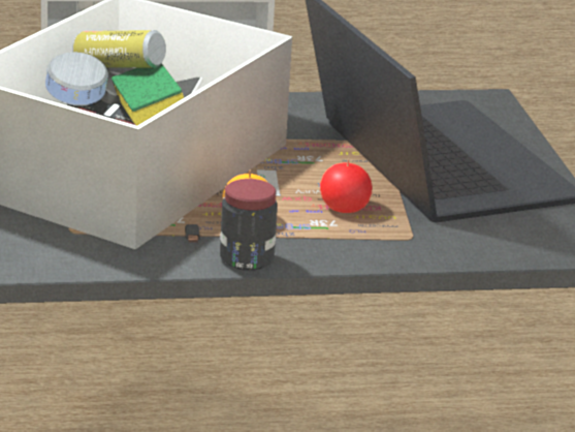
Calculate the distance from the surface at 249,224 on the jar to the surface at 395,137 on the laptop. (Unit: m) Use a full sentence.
As the crow flies, the surface at 249,224 on the jar to the surface at 395,137 on the laptop is 0.3 m.
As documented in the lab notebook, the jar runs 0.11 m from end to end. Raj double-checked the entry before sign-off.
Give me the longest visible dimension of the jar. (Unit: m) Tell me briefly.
The longest visible dimension of the jar is 0.11 m.
